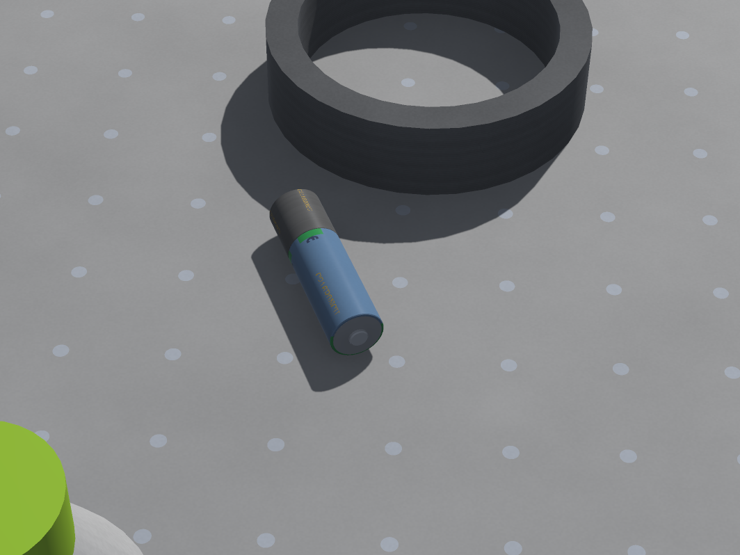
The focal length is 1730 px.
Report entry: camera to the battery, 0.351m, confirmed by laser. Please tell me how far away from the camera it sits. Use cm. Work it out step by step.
Distance ≈ 35.1 cm (as stated)
So the depth is 35.1 cm.
